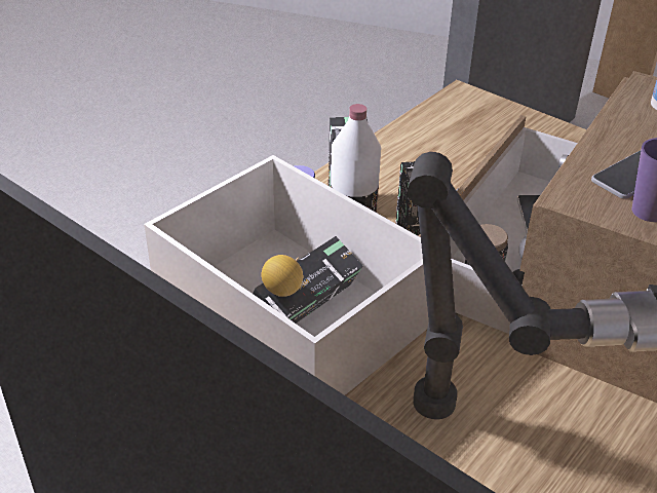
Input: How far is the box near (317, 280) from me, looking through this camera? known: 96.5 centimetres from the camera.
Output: No need to estimate: it's 96.5 centimetres.
